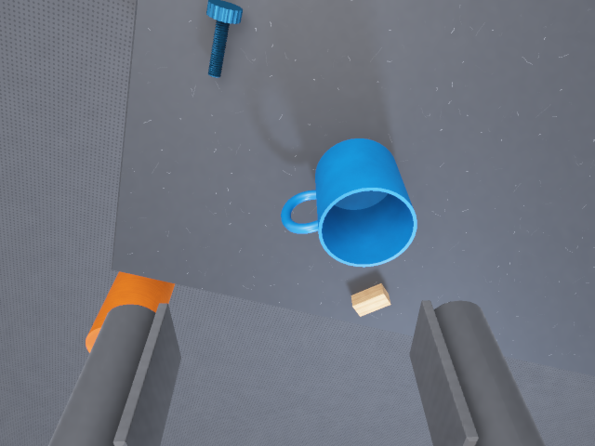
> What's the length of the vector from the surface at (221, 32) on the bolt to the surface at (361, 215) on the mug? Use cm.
23cm.
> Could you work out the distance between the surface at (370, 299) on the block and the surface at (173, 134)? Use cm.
31cm.
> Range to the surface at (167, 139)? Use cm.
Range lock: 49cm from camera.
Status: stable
49cm.
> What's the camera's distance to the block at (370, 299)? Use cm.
60cm.
